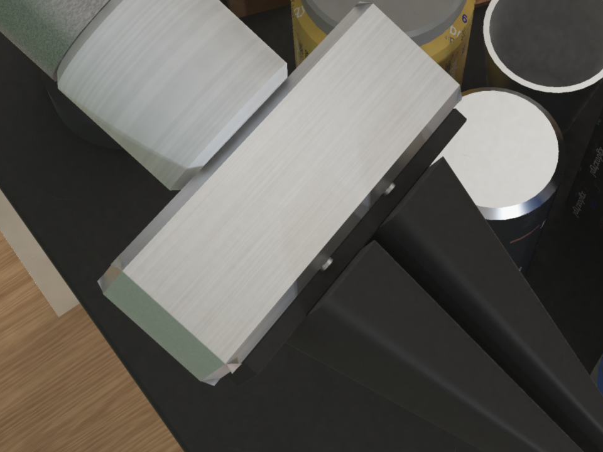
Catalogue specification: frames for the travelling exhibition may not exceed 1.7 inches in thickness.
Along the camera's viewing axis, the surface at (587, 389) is 15.9 inches out.
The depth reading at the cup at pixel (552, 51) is 27.9 inches.
